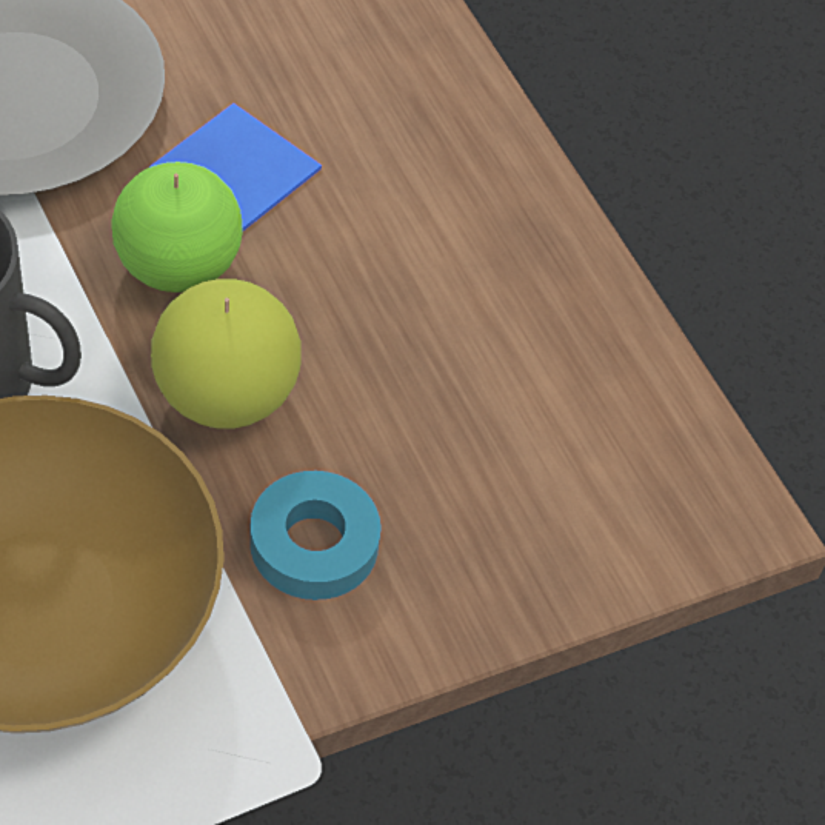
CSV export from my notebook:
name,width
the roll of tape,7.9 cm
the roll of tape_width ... 7.9 cm
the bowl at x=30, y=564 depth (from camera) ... 120.8 cm
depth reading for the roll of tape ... 118.9 cm
